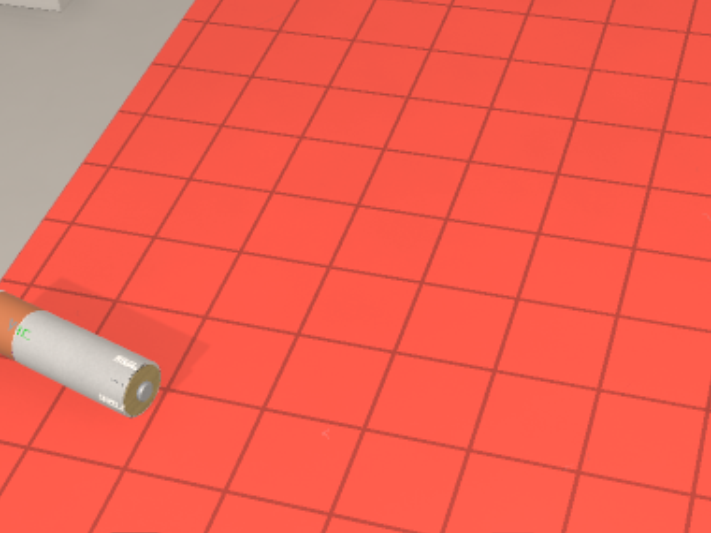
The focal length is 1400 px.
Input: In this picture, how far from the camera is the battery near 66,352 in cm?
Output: 33.1cm.
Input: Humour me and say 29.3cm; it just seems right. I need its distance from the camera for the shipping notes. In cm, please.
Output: 33.1cm.
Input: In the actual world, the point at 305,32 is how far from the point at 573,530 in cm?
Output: 20.4cm.
